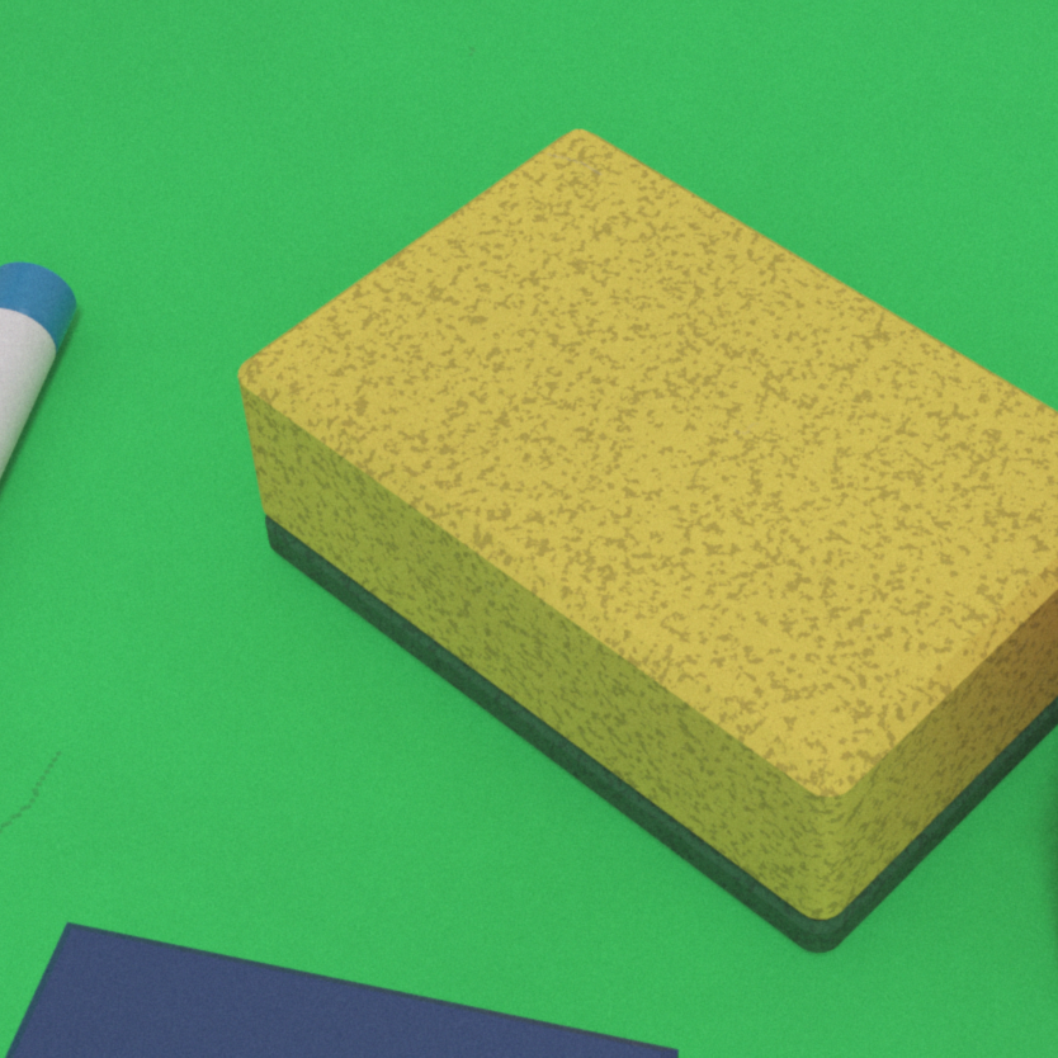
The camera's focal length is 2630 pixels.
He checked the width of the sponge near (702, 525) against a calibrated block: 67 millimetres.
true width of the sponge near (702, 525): 67 millimetres.
